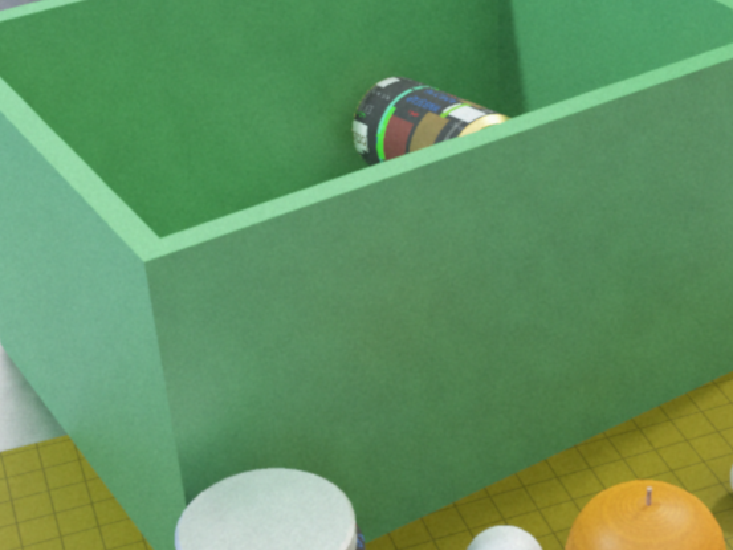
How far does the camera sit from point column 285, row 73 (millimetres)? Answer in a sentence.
The camera sees point column 285, row 73 at a depth of 1037 mm.
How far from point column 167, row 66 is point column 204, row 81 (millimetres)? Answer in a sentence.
The vector from point column 204, row 81 to point column 167, row 66 has a length of 29 mm.
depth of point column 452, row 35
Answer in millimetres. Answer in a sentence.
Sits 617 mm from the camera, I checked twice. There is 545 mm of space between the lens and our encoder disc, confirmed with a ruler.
In camera coordinates, point column 452, row 35 has a depth of 617 mm.
